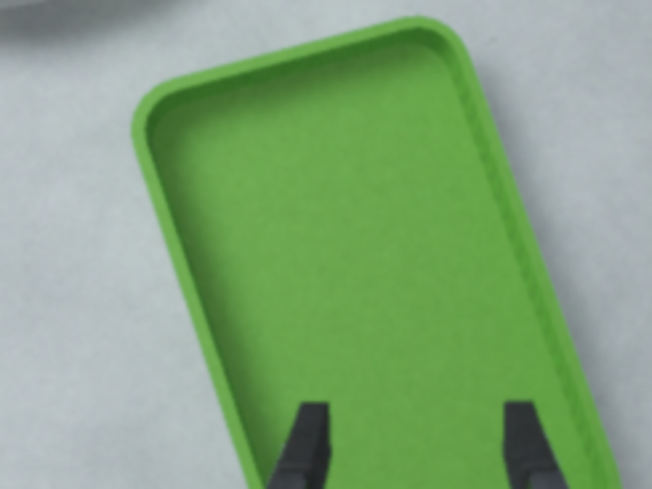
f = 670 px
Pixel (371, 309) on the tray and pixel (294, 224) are 4.5cm apart.
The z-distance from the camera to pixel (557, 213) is 27.2cm.
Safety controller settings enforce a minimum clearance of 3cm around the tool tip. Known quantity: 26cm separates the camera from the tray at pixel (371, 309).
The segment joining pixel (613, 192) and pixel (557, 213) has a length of 2.8cm.
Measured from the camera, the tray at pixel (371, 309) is 26cm away.
